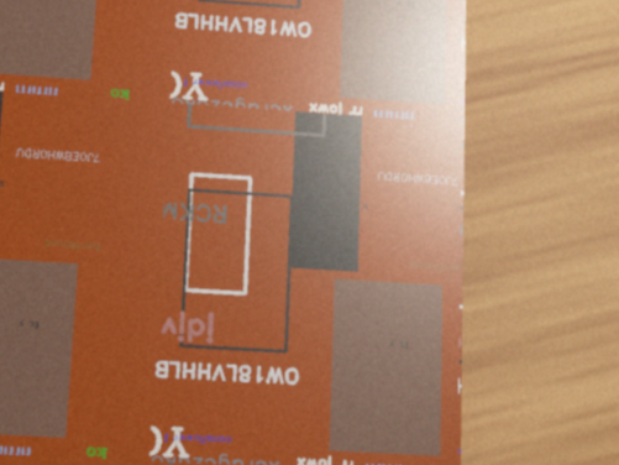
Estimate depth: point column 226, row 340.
about 45.1 centimetres
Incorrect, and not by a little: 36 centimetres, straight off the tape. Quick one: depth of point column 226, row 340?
36 centimetres
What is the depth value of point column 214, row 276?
about 36.3 centimetres
